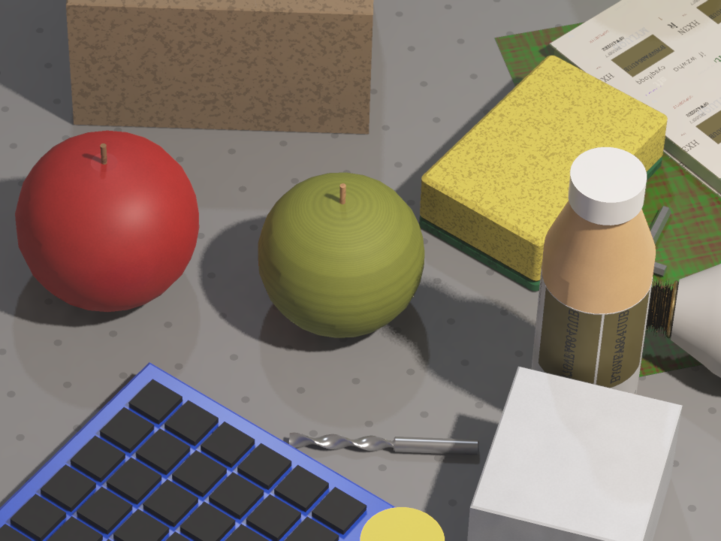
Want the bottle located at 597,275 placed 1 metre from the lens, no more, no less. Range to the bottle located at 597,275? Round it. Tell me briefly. Measured from the camera, the bottle located at 597,275 is 1.2 metres away.
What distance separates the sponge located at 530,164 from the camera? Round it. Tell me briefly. Relative to the camera, the sponge located at 530,164 sits at a depth of 1.4 metres.
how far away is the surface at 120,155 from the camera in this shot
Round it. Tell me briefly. The surface at 120,155 has a depth from the camera of 1.3 metres.
